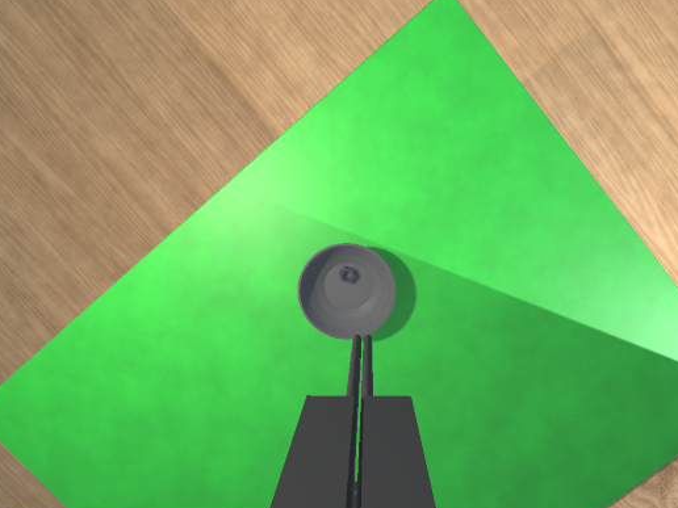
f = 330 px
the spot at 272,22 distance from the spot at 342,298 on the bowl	1033 mm
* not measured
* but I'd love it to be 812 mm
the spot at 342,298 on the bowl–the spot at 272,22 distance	1033 mm
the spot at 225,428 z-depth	505 mm
